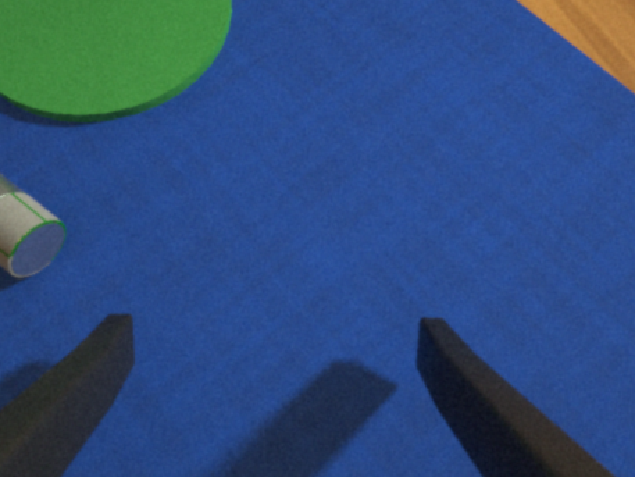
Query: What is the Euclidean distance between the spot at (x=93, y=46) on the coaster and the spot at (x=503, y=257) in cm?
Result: 13.9 centimeters
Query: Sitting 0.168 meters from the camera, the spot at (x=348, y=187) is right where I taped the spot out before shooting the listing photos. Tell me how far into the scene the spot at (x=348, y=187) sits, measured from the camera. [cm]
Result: 16.8 centimeters
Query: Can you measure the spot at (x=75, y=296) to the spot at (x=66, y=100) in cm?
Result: 5.9 centimeters
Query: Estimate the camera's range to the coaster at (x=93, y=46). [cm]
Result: 17.8 centimeters
